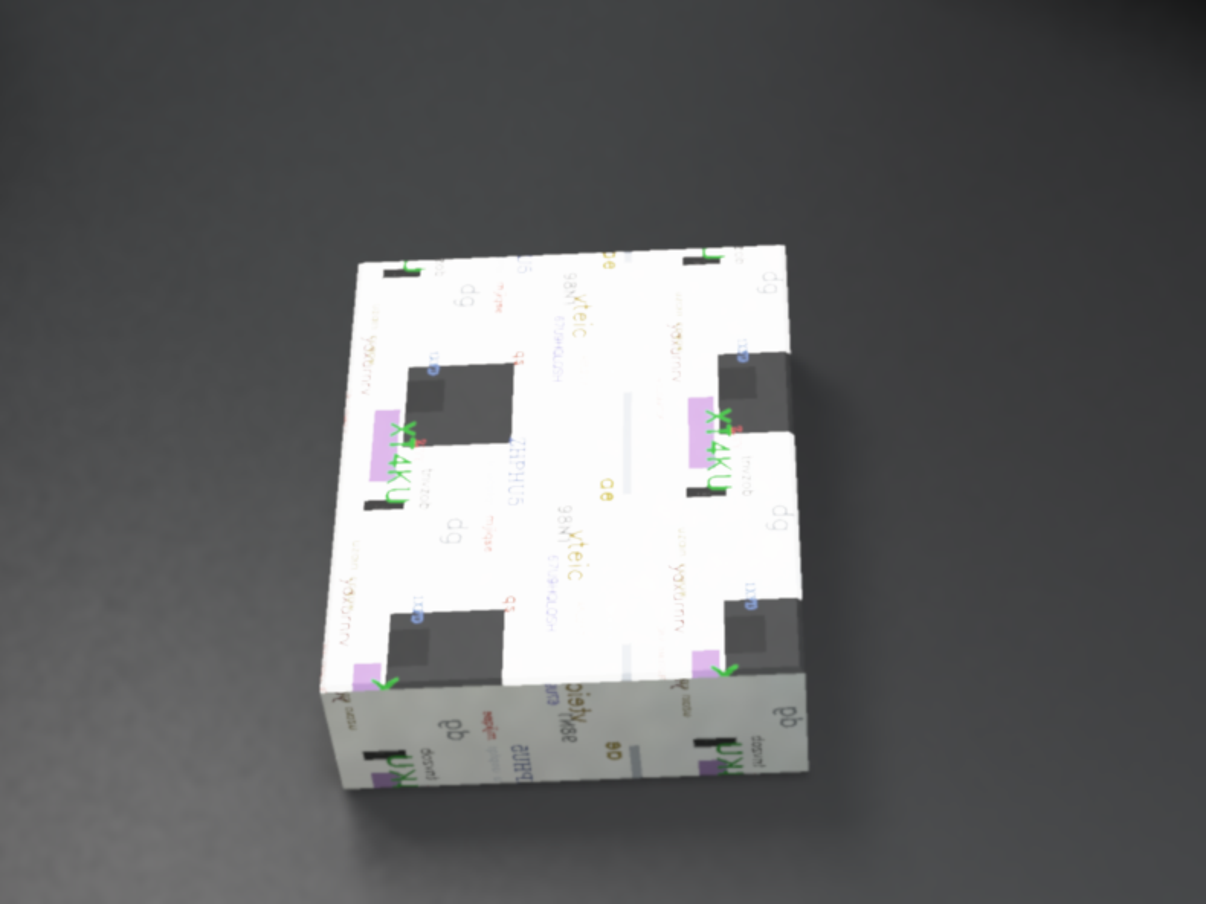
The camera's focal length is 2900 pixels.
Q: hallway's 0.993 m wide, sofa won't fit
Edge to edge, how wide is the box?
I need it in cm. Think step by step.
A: Distance from the camera ≈ 45.9 cm
Edge pixels: (336, 526), (795, 508)
Span in pixels = √((795 - 336)² + (526 - 508)²) = 459 px
Real span = distance from the camera · span in pixels / focal length = 45.9 · 459 / 2900 = 7.3 cm
